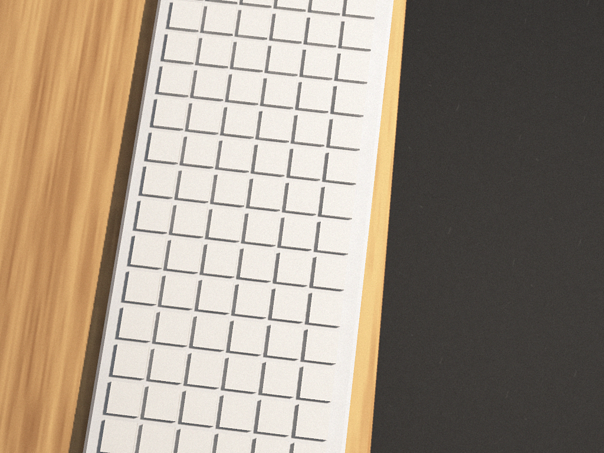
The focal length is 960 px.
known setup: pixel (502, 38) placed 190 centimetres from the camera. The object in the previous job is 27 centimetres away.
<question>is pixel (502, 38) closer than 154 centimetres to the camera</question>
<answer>no</answer>
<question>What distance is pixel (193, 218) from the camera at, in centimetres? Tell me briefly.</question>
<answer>67 centimetres.</answer>
